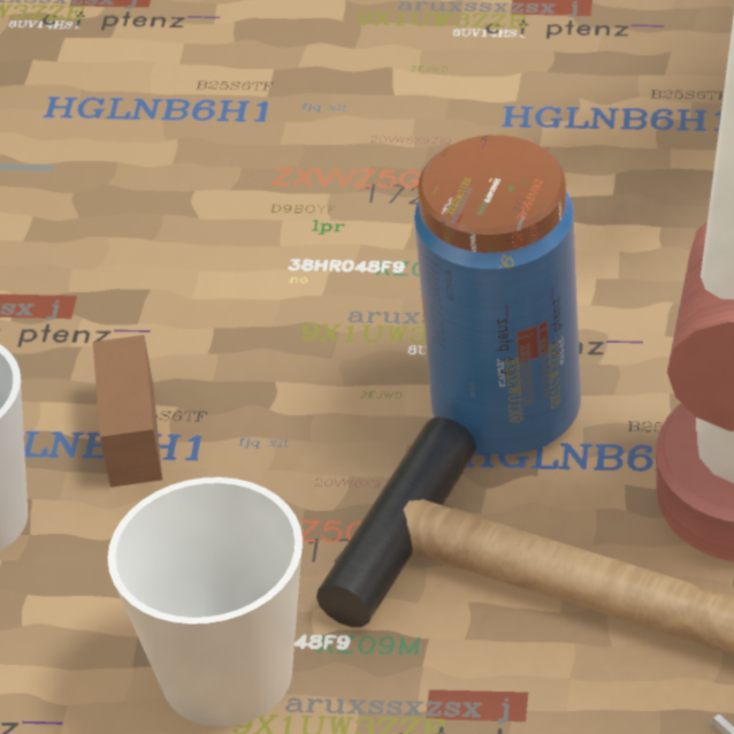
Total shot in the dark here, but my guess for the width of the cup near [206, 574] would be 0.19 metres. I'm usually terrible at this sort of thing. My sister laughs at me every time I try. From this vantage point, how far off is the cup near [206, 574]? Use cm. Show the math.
True size ≈ 7.4 cm
Opposite edges: (119, 594), (296, 608)
Size in the image = √((296 - 119)² + (608 - 594)²) = 178 px
Focal length ≈ 3150 px
Depth = focal length · true size / size in the image = 3150 · 7.4 / 178 = 131.0 cm
